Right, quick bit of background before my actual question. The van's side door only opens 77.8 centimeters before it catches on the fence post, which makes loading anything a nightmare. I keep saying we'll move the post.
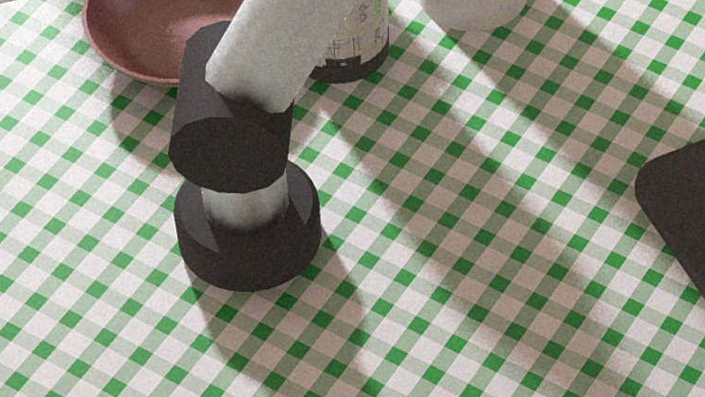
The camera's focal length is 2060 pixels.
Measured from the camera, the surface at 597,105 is 134.5 centimeters away.
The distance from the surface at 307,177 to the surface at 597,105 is 20.8 centimeters.
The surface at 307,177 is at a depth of 127.1 centimeters.
